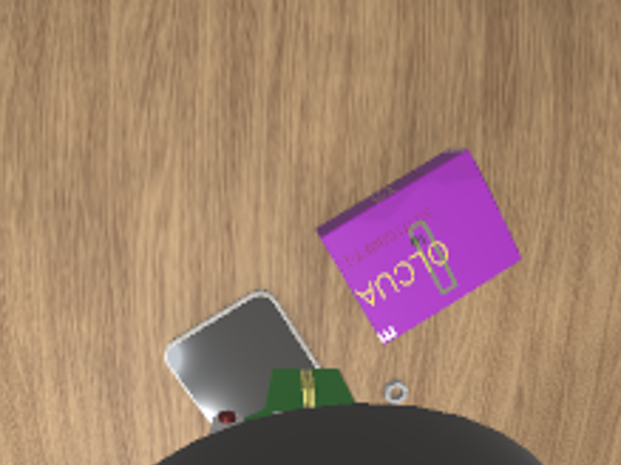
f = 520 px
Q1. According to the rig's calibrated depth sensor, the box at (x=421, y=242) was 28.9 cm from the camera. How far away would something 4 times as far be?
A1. 115.6 cm

